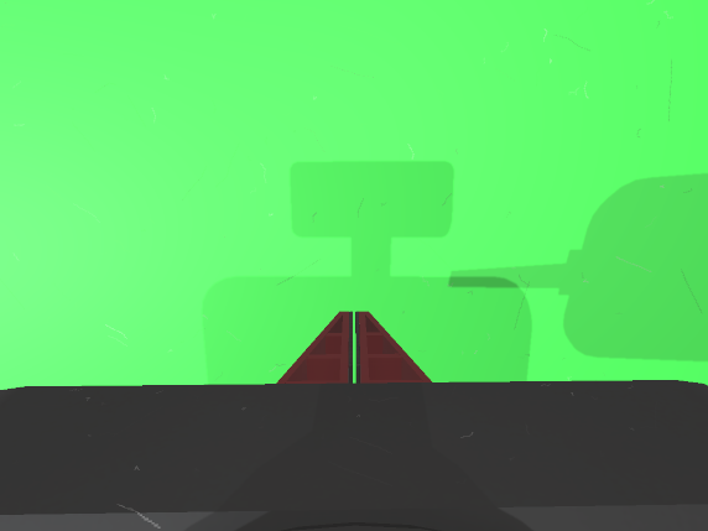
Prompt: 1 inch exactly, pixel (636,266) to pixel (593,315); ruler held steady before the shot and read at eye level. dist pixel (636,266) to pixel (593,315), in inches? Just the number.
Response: 1

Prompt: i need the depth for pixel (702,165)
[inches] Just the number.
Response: 6.9

